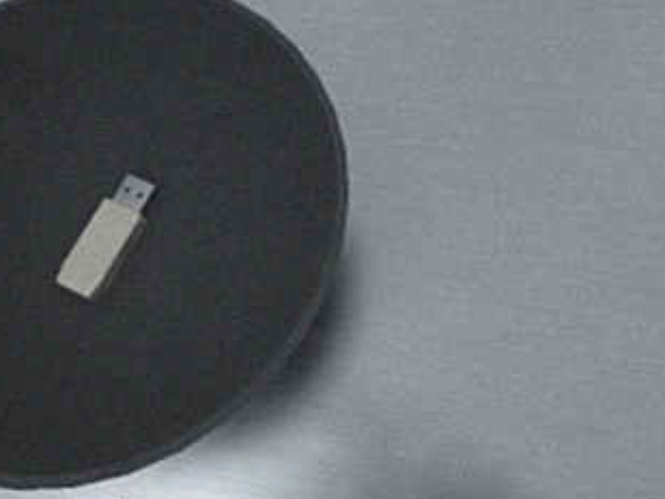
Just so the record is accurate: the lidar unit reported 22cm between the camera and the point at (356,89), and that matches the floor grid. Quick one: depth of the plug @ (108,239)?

About 19.6cm.

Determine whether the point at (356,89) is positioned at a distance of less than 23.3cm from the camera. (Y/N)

Y.

